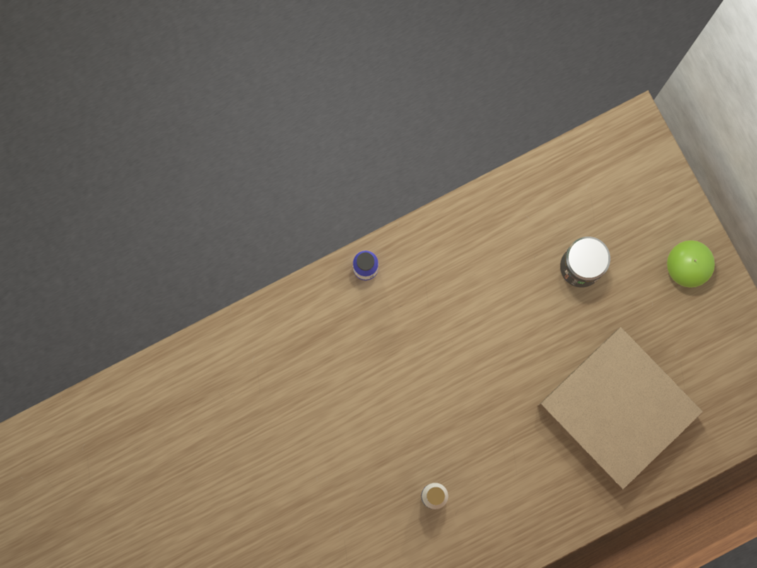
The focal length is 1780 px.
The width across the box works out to 0.19 m.
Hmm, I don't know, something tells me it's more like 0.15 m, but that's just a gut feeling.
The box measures 0.19 m across.
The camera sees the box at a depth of 3 m.
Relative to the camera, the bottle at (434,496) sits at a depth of 2.94 m.
